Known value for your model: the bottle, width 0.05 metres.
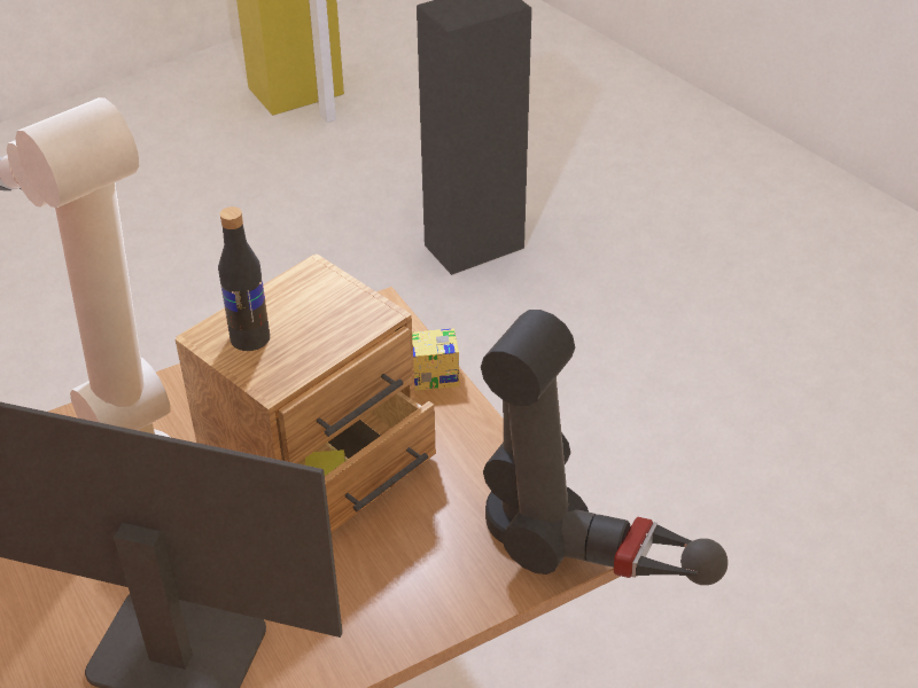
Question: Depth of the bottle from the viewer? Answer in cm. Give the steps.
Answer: Actual size ≈ 5.0 cm (given)
Endpoints: (221, 281), (261, 275)
Size in the image = √((261 - 221)² + (281 - 275)²) = 40 px
Focal length ≈ 1300 px
Distance = focal length × actual size / size in the image = 1300 × 5.0 / 40 = 162.5 cm
